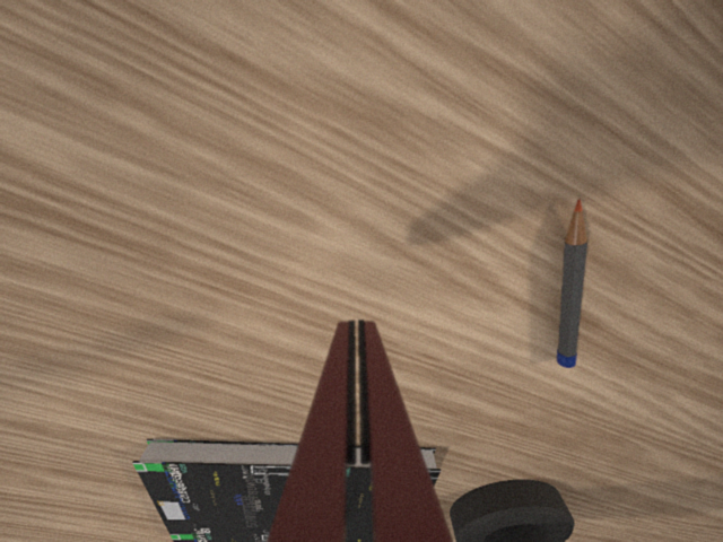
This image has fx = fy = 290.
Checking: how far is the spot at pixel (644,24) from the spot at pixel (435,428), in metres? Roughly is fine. 0.2m
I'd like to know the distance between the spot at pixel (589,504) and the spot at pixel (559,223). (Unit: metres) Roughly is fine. 0.27m
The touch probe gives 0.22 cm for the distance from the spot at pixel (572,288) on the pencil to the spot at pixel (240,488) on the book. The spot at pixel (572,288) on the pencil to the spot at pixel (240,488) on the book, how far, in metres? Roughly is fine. I think there's been a mix-up: it looks like 0.22m, not 0.22 cm.
